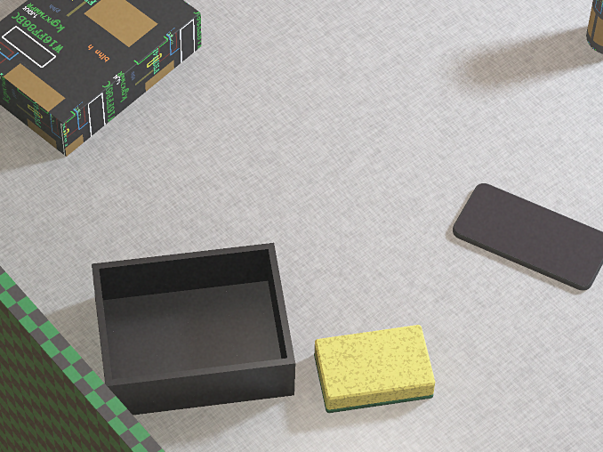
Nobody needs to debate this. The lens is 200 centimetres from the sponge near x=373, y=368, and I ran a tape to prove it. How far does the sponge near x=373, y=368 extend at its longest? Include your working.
Depth ~ 200.0 cm (your figure)
Edges: (319, 376), (429, 360)
Size in the image = sqrt((429 - 319)**2 + (376 - 360)**2) = 111 px
Focal length ~ 2180 px
True size = depth * size in the image / focal length = 200.0 * 111 / 2180 = 10.2 cm
